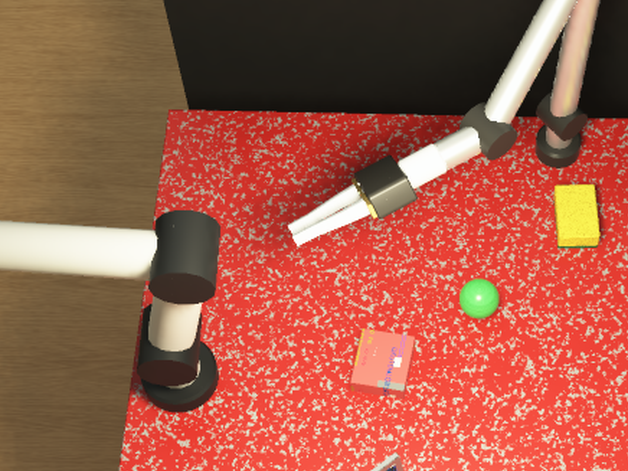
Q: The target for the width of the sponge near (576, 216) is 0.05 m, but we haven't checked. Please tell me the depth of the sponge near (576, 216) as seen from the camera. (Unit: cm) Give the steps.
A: Actual size ≈ 6.1 cm
Endpoints: (555, 218), (596, 214)
Apparent size = √((596 - 555)² + (218 - 214)²) = 41 px
Focal length ≈ 1530 px
Distance from the camera = focal length · actual size / apparent size = 1530 · 6.1 / 41 = 227.6 cm
